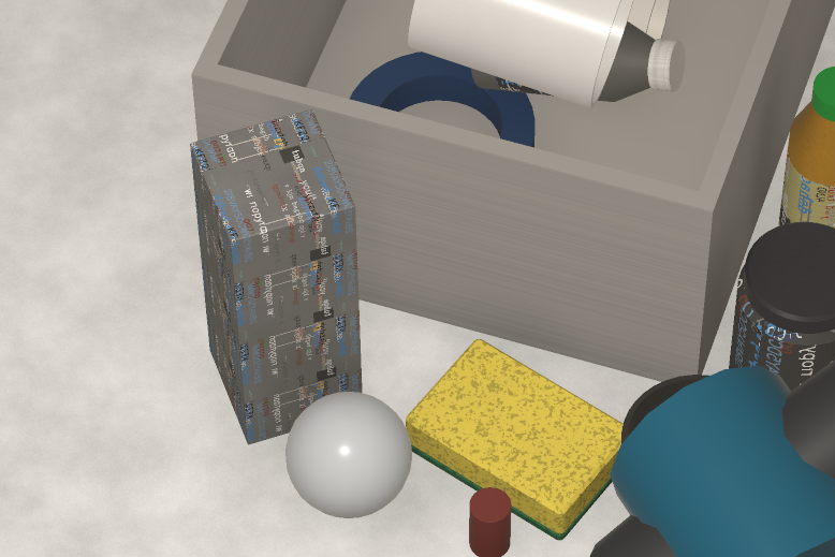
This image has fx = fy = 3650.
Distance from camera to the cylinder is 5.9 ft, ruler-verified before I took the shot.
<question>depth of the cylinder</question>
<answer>5.9 ft</answer>
